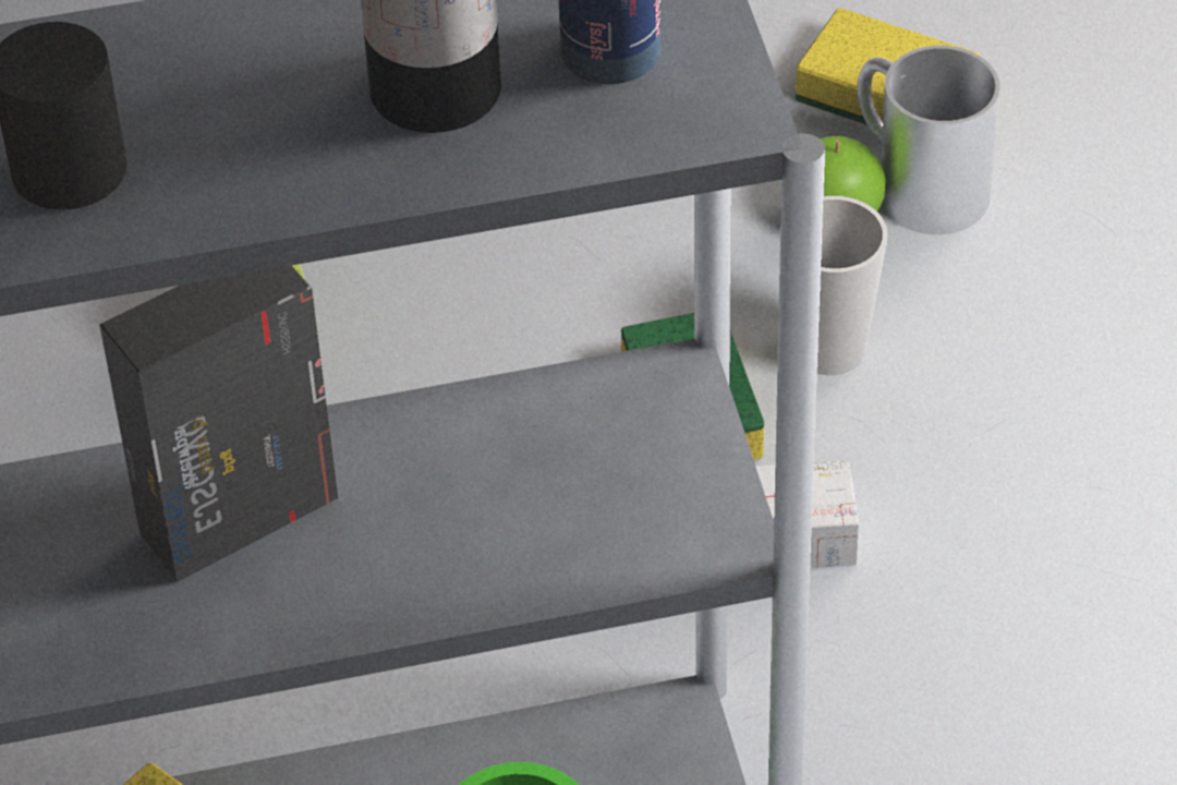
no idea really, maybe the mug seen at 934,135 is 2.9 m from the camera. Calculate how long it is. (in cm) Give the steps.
Depth ≈ 235.0 cm
Endpoints: (919, 48), (958, 230)
Size in the image = √((958 - 919)² + (230 - 48)²) = 186 px
Focal length ≈ 3460 px
Real size = depth · size in the image / focal length = 235.0 · 186 / 3460 = 12.6 cm
